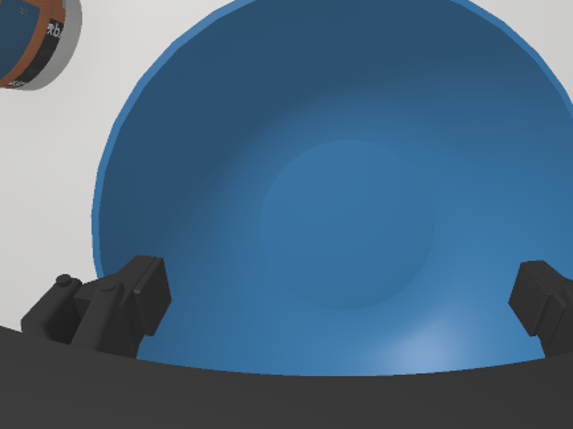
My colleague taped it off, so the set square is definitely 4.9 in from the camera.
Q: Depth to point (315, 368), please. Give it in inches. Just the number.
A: 6.3
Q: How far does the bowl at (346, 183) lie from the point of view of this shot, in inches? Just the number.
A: 6.1
